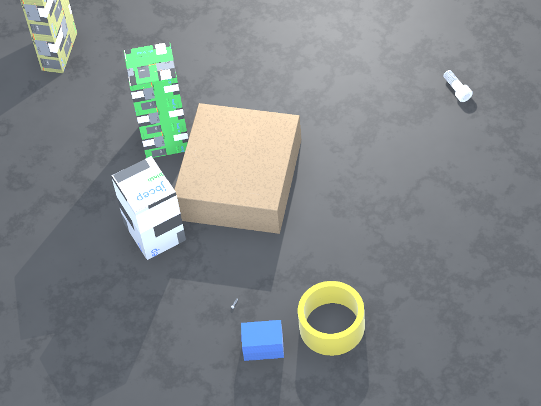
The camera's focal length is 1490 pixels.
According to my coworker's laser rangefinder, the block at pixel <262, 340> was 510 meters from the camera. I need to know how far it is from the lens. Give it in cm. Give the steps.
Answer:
510 meters can't be right, so I'll go by the picture.
Actual size ≈ 5.6 cm
Edges: (242, 341), (282, 338)
Size in the image = sqrt((282 - 242)^2 + (341 - 338)^2) = 40 px
Distance = focal length * actual size / size in the image = 1490 * 5.6 / 40 = 208.6 cm
